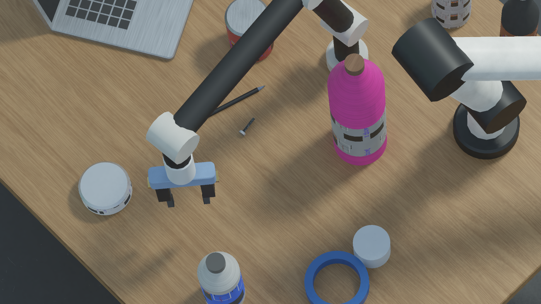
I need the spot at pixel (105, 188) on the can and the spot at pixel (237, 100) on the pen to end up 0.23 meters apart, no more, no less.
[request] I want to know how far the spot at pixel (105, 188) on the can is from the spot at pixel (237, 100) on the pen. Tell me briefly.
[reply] 0.27 meters
